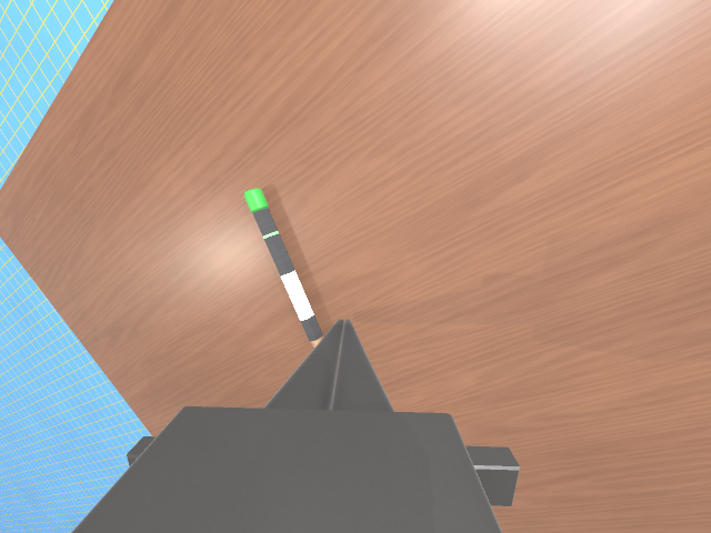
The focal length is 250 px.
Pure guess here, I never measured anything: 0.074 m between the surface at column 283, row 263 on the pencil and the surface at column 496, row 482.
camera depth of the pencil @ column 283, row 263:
0.143 m
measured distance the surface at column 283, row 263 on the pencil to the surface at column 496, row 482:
0.124 m
